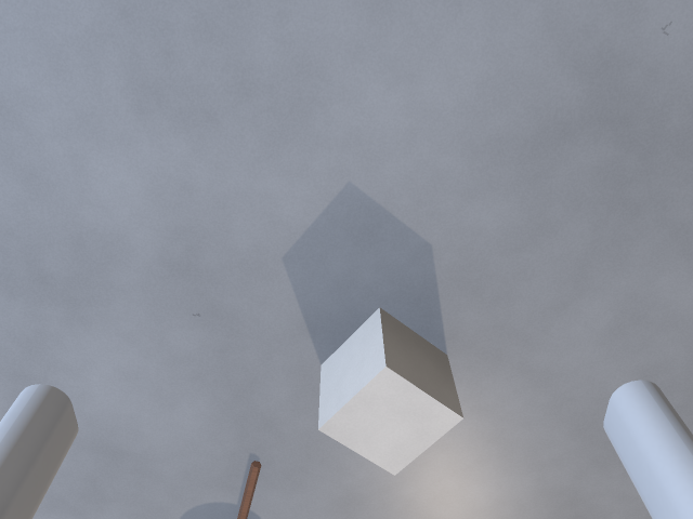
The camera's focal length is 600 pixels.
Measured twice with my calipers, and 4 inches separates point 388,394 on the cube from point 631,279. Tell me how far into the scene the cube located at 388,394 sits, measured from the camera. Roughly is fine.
Depth: 8 inches.

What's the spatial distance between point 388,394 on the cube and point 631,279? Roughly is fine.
It comes to 4 inches.

